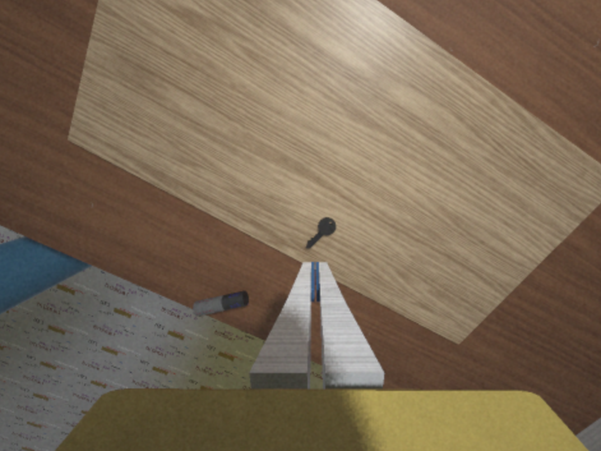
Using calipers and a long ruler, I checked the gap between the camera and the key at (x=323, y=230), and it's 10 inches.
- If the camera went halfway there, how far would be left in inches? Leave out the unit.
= 5
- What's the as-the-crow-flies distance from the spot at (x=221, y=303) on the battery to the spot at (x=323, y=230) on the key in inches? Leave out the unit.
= 6
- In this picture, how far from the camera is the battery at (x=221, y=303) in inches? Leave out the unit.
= 11
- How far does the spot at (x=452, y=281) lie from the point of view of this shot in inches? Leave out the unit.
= 11
